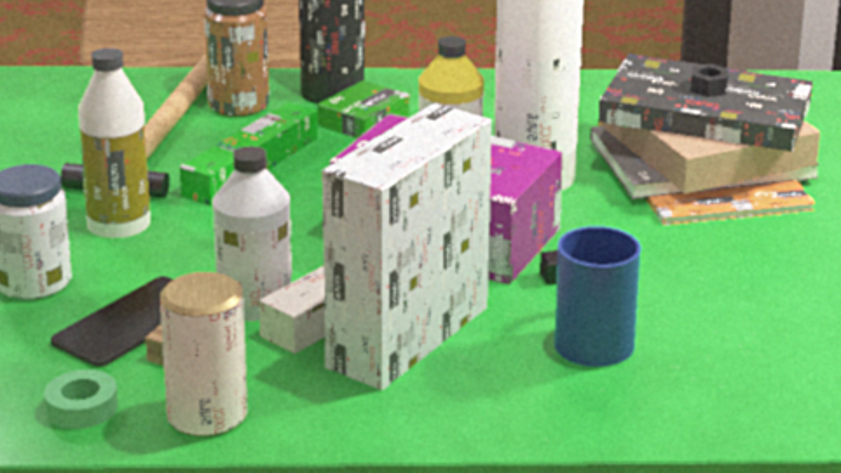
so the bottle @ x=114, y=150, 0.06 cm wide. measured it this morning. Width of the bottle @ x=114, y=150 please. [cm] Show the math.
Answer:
0.06 cm can't be right, so I'll go by the picture.
Distance ≈ 172.5 cm
Endpoints: (80, 144), (143, 140)
Size in the image = sqrt((143 - 80)^2 + (144 - 140)^2) = 63 px
Focal length ≈ 1760 px
True size = distance * size in the image / focal length = 172.5 * 63 / 1760 = 6.2 cm
